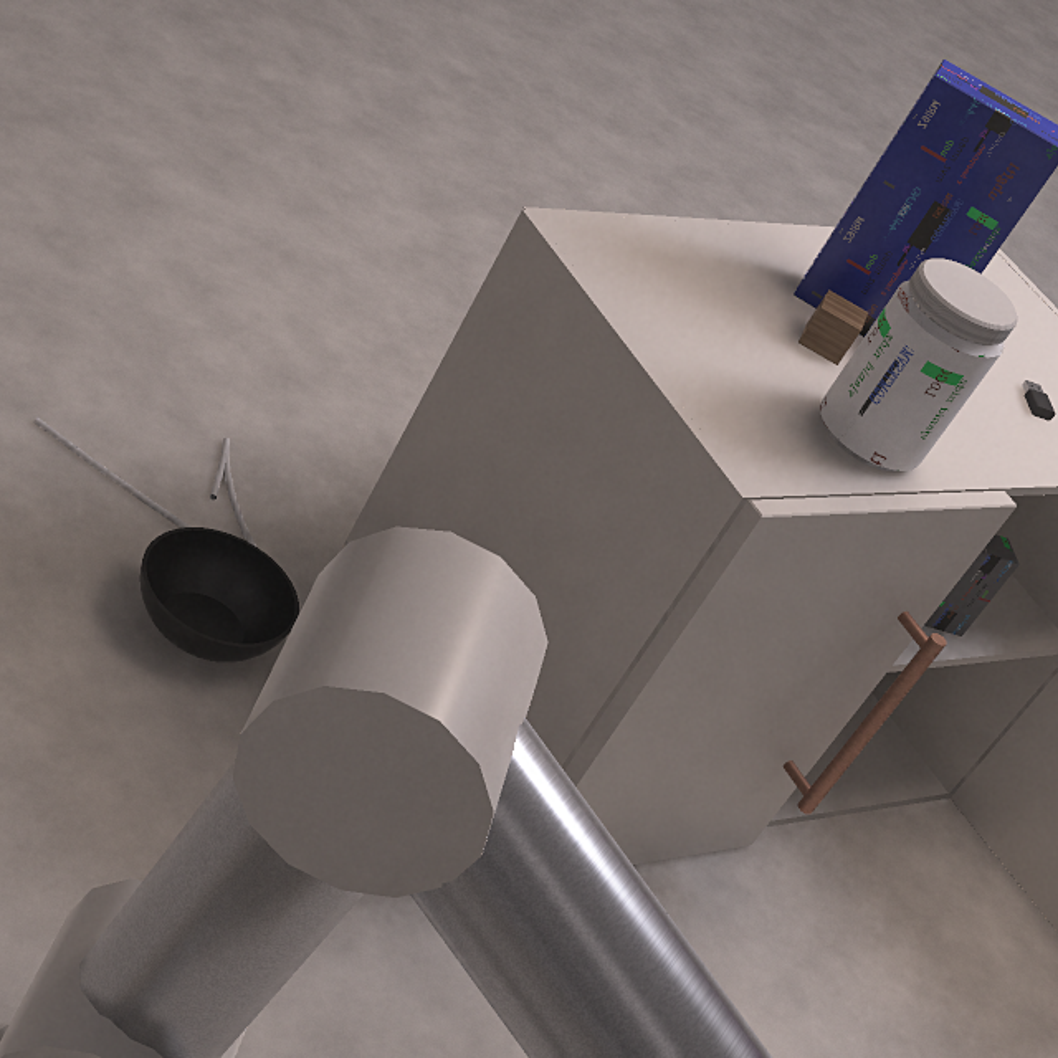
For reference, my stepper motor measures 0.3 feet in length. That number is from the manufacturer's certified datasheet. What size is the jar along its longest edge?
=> ~0.4 feet
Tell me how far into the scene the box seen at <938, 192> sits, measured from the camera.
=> ~4.4 feet
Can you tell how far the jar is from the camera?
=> ~4.1 feet
